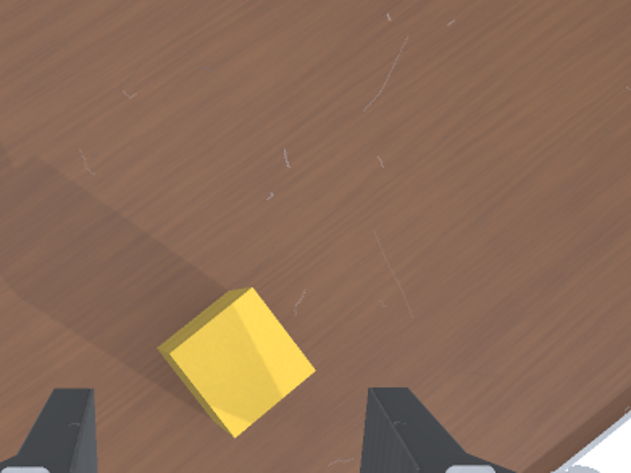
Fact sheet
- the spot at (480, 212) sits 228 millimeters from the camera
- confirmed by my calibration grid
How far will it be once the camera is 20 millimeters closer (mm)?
208 millimeters
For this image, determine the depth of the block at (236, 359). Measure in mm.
approximately 168 millimeters
